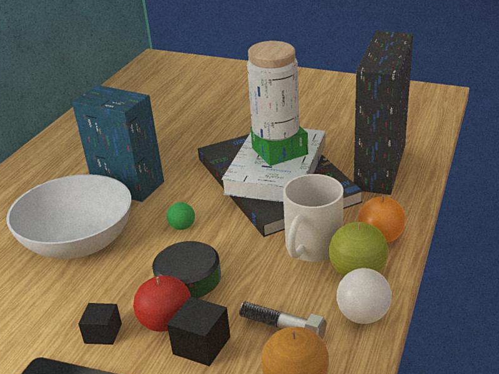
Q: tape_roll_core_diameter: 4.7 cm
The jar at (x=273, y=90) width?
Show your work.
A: Depth ≈ 97.5 cm
Edge pixels: (249, 91), (298, 90)
Apparent size = √((298 − 249)² + (91 − 90)²) = 49 px
Focal length ≈ 680 px
Physical size = depth × apparent size / focal length = 97.5 × 49 / 680 = 7.0 cm
